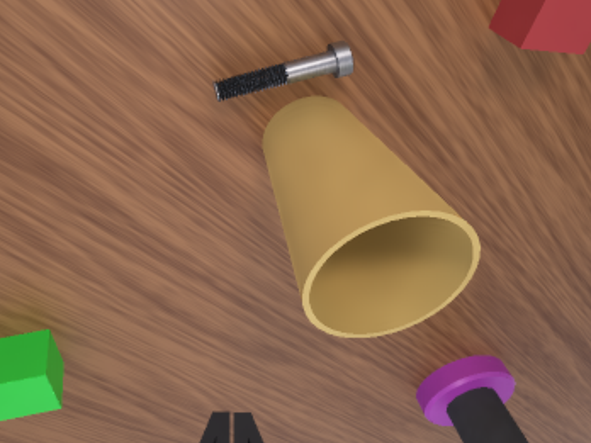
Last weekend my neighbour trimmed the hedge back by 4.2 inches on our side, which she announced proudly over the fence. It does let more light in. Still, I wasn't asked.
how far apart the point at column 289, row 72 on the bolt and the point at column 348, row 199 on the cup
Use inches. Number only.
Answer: 3.2
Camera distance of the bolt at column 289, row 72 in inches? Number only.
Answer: 10.6
